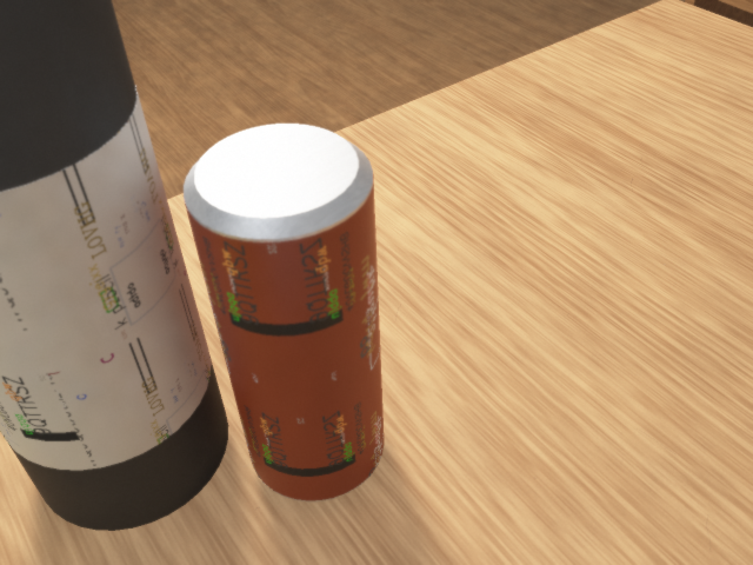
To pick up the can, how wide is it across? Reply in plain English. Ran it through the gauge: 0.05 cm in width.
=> I think there's been a mix-up: it looks like 0.05 meters, not 0.05 cm.
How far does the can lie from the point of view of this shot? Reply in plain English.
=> Approximately 0.203 meters.
